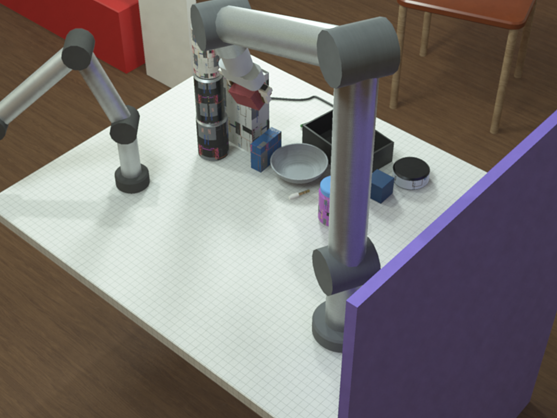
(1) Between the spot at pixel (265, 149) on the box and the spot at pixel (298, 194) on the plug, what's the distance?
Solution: 13 cm
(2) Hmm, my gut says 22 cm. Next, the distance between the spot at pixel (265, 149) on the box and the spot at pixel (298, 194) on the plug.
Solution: 13 cm
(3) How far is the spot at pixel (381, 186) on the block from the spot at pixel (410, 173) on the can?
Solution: 9 cm
